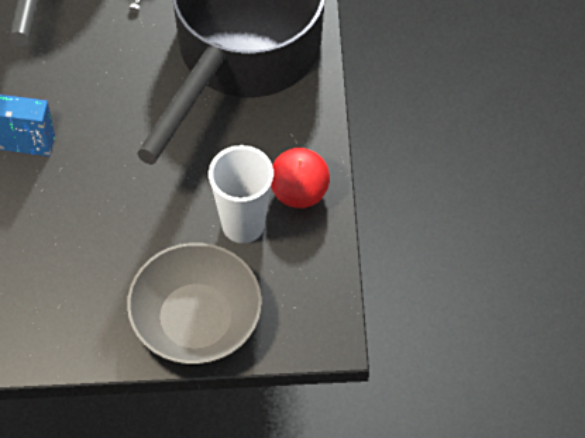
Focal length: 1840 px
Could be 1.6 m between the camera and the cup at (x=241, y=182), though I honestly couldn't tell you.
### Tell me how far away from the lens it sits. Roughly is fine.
2 m

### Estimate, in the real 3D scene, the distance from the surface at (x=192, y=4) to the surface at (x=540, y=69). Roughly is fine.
1.1 m

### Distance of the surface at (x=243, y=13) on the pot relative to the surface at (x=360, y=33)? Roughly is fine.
1.1 m

